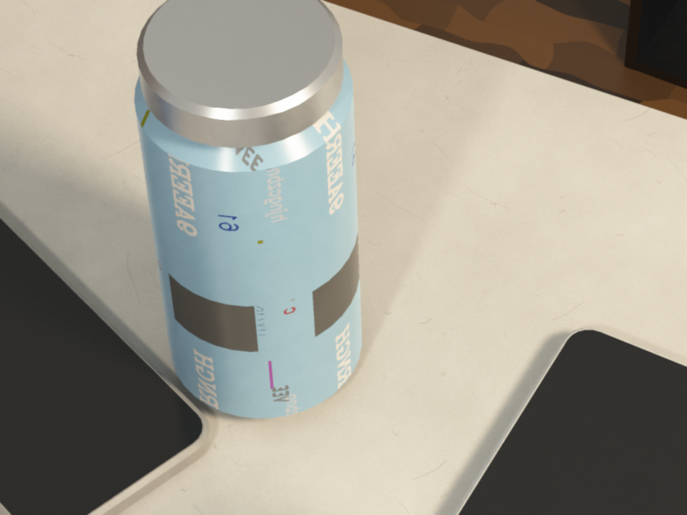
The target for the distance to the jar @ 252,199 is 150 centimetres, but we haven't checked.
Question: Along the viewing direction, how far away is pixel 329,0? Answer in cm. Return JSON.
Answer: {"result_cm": 221.3}

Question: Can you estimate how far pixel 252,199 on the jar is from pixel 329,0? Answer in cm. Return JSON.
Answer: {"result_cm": 162.5}

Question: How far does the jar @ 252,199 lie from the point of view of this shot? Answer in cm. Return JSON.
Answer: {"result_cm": 60.7}

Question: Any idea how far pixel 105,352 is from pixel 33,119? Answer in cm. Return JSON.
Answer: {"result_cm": 11.9}

